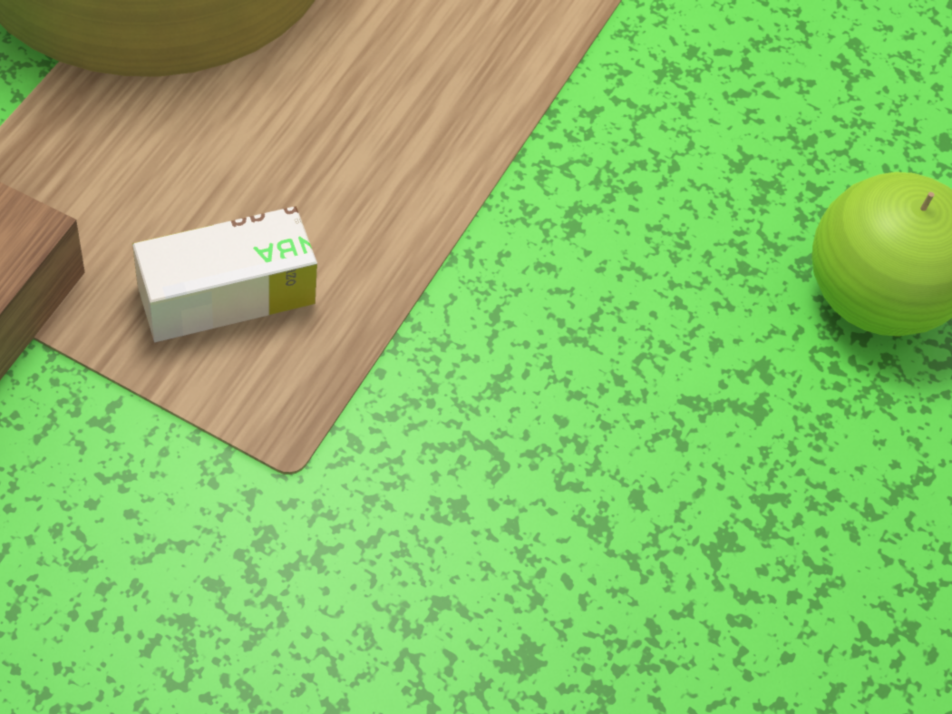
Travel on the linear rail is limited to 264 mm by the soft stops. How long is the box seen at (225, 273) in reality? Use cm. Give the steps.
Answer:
Depth ~ 71.2 cm
Edges: (140, 293), (313, 252)
Size in the image = sqrt((313 - 140)**2 + (293 - 252)**2) = 178 px
Focal length ~ 1640 px
Real size = depth * size in the image / focal length = 71.2 * 178 / 1640 = 7.7 cm
